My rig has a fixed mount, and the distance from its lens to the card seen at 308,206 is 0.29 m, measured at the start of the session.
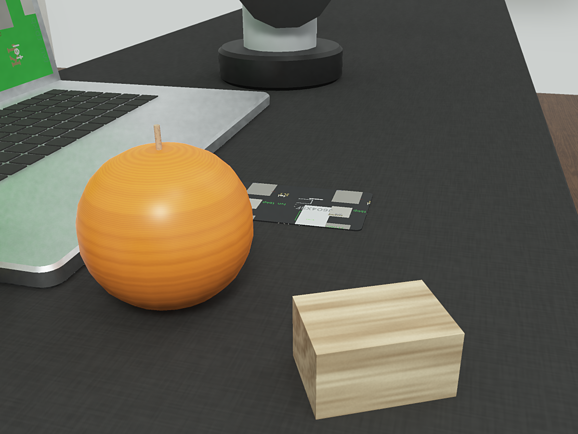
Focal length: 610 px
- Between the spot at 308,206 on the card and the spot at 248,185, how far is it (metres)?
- approximately 0.04 m
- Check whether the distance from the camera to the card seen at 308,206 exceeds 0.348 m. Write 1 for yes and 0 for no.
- 0
